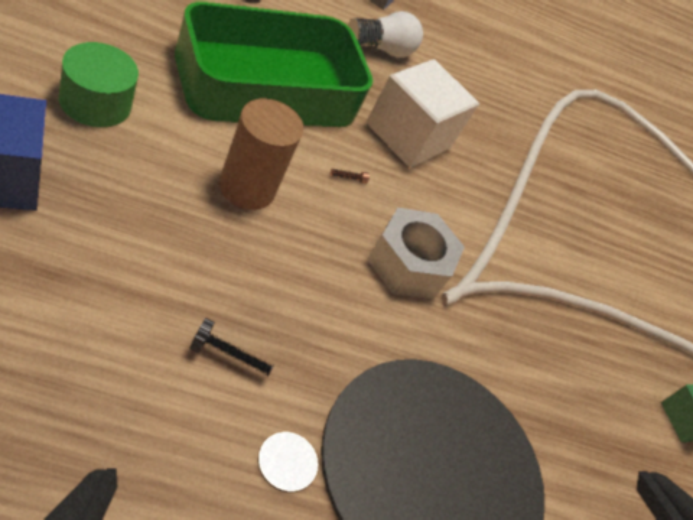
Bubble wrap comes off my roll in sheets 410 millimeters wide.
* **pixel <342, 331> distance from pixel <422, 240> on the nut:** 71 millimeters
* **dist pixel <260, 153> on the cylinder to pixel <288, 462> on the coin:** 135 millimeters
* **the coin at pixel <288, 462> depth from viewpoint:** 305 millimeters
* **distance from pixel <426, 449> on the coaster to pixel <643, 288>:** 193 millimeters
